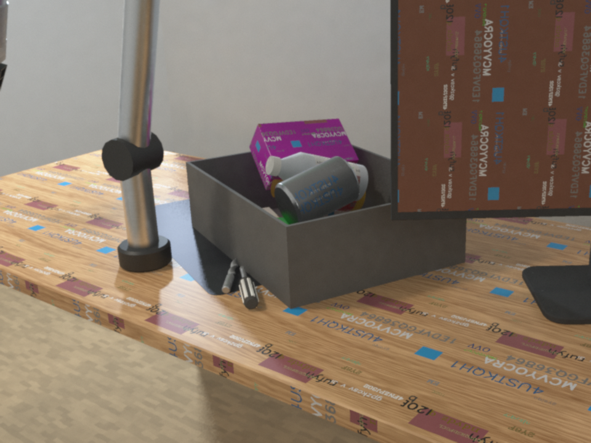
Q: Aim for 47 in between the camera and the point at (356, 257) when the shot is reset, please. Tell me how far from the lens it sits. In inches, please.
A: 41.6 in.
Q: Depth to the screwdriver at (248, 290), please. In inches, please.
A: 41.1 in.
